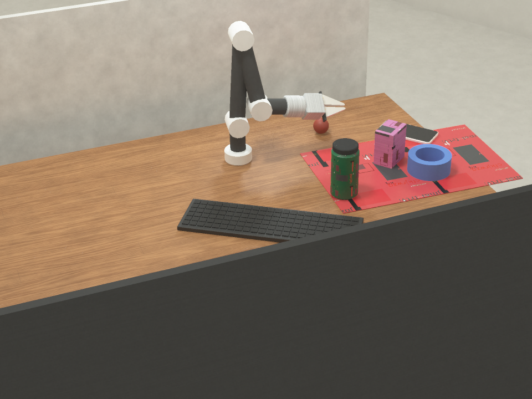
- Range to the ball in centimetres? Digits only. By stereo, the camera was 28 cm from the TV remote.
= 265
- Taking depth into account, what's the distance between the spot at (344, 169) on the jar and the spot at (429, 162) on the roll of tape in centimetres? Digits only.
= 25
